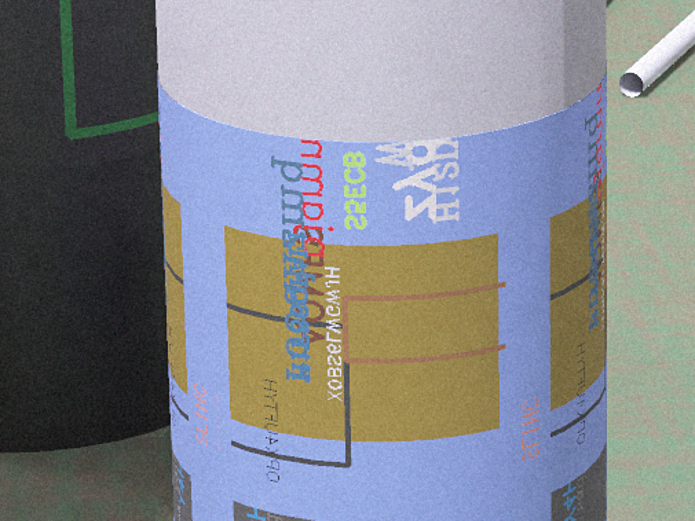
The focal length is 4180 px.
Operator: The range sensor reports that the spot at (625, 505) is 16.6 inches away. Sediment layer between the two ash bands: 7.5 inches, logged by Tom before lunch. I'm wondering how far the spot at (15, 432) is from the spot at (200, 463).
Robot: Taking depth into account, the spot at (200, 463) and the spot at (15, 432) are 3.8 inches apart.
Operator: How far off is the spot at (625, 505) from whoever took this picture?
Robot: The camera sees the spot at (625, 505) at a depth of 16.6 inches.
